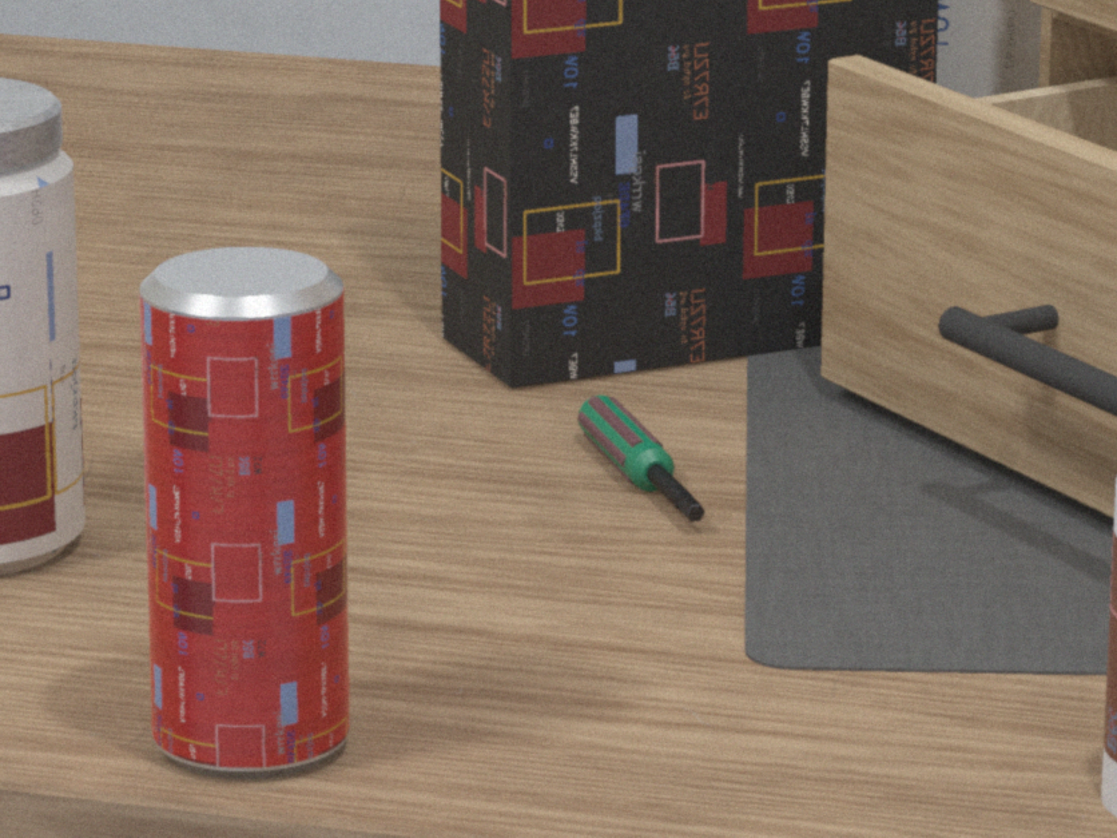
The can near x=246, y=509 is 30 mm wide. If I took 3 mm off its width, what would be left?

It works out to 27 mm.

